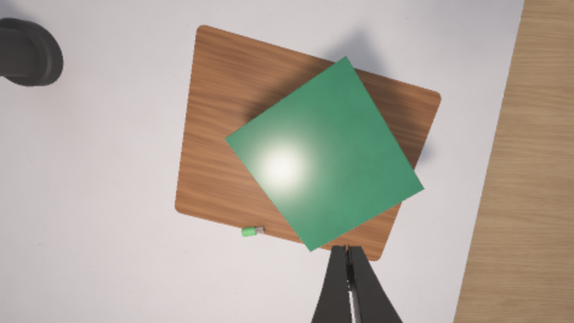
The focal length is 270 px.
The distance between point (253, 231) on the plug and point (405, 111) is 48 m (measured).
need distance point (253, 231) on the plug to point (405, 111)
I think there's been a mix-up: it looks like 0.313 m, not 48 m.

